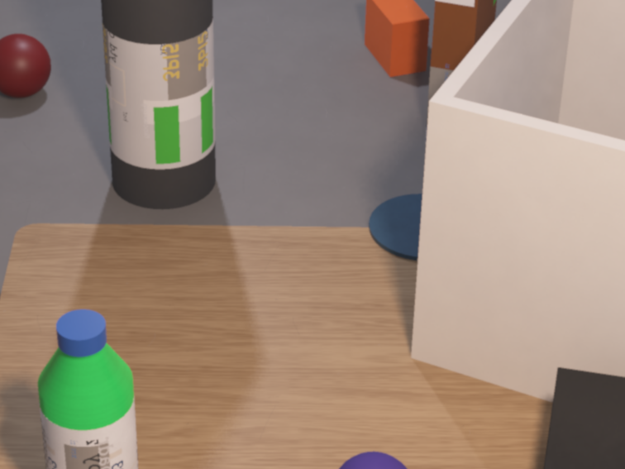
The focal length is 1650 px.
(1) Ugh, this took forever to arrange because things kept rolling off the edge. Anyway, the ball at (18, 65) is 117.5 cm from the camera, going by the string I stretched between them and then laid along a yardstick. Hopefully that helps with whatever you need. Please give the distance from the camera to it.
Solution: 117.5 cm
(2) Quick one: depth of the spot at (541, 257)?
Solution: 89.3 cm
